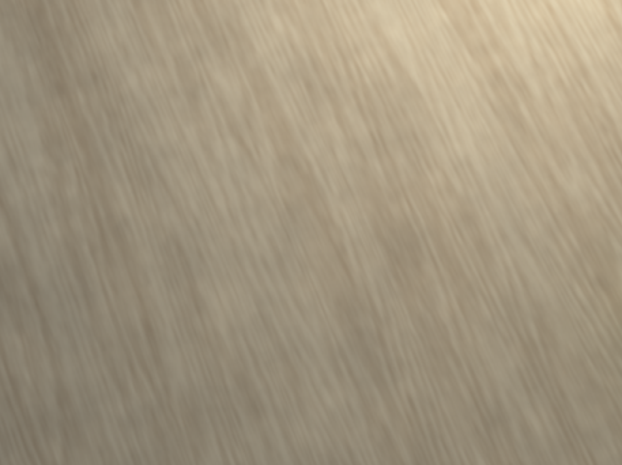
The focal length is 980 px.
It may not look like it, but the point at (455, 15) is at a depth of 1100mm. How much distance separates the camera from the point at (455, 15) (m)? 1.1 m
